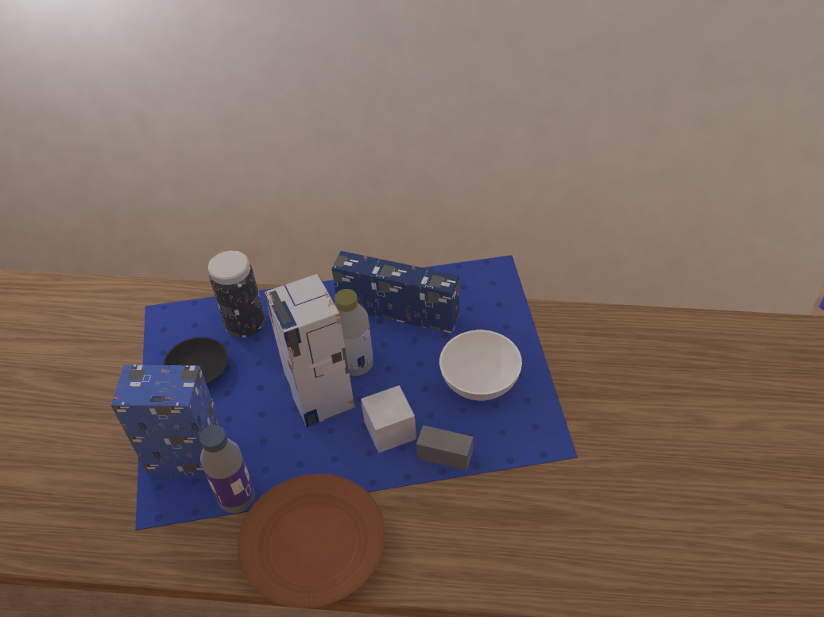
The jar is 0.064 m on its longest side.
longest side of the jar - 0.064 m
